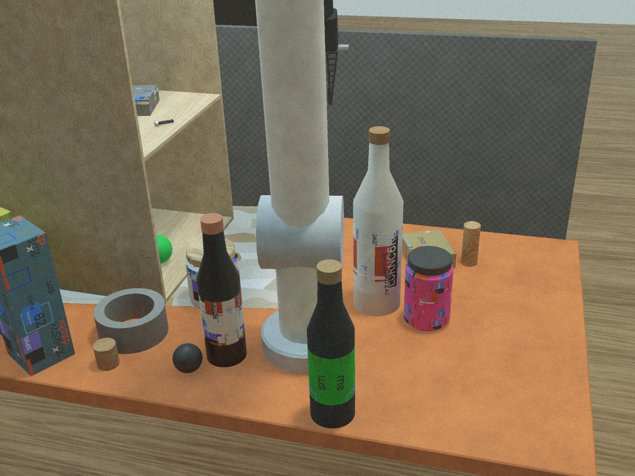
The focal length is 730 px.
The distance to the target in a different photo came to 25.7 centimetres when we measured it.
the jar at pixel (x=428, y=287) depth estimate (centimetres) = 108.9
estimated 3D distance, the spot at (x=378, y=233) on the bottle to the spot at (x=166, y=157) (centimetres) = 53.8
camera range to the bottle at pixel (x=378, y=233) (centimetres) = 109.8
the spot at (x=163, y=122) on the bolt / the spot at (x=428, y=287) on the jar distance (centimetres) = 50.9
